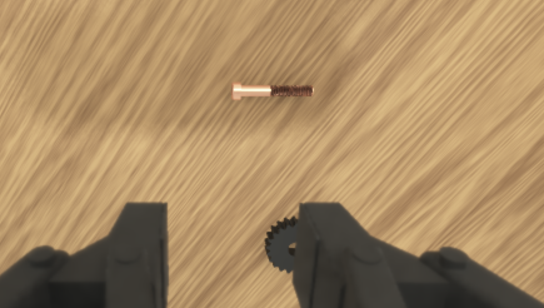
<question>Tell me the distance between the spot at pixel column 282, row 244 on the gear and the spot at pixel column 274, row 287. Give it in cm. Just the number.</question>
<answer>3.8</answer>
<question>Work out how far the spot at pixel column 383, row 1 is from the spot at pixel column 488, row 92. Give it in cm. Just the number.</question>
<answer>7.6</answer>
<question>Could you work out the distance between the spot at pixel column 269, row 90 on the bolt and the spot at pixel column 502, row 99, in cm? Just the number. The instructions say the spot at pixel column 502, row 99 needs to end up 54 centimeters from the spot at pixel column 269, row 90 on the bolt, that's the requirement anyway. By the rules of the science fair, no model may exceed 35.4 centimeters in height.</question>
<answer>12.4</answer>
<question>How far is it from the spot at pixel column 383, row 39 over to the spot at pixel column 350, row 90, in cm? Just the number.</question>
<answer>3</answer>
